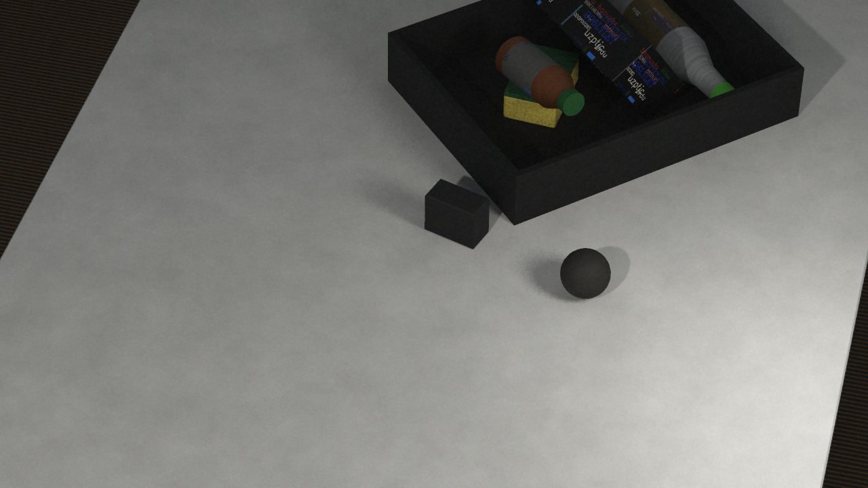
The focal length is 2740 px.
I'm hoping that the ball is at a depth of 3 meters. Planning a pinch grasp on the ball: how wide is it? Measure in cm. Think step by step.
Depth ≈ 304.3 cm
Opposite edges: (567, 291), (603, 255)
Size in pixels = √((603 − 567)² + (291 − 255)²) = 51 px
Real size = depth × size in pixels / focal length = 304.3 × 51 / 2740 = 5.7 cm
